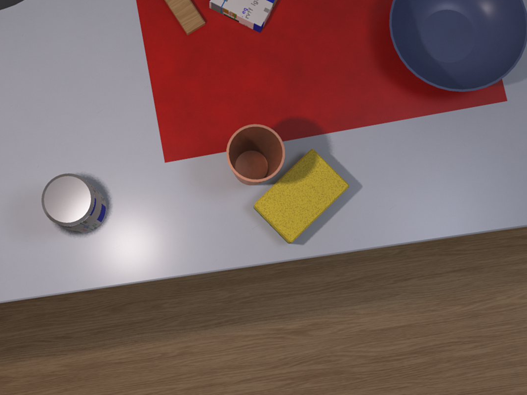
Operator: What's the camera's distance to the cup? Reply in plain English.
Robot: Along the camera's viewing axis, the cup is 44.5 inches out.
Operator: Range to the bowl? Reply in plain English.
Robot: The scene depth at the bowl is 45.4 inches.
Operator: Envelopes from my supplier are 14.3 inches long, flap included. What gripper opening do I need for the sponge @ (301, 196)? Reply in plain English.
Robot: Edge to edge, the sponge @ (301, 196) spans 2.8 inches.
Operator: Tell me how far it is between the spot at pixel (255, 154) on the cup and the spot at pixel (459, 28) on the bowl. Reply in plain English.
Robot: As the crow flies, the spot at pixel (255, 154) on the cup to the spot at pixel (459, 28) on the bowl is 13.5 inches.
